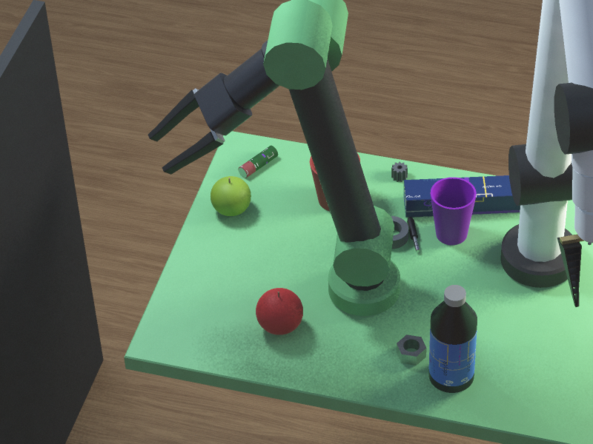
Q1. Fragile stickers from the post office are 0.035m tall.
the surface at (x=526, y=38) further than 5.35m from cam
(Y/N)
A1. N

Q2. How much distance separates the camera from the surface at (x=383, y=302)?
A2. 2.74m

